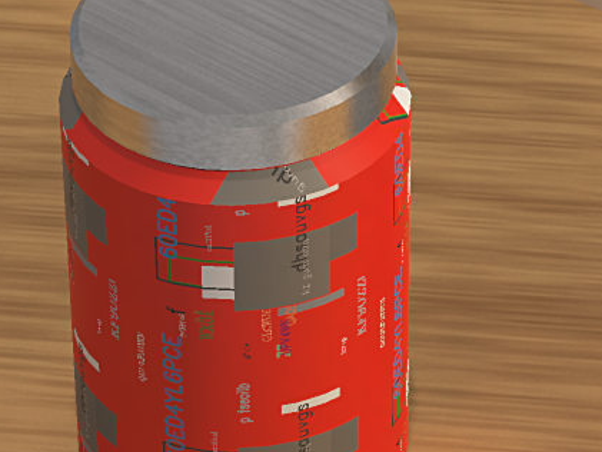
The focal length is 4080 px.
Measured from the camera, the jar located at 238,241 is 86.1cm away.
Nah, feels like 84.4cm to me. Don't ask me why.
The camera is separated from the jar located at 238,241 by 86.1cm.
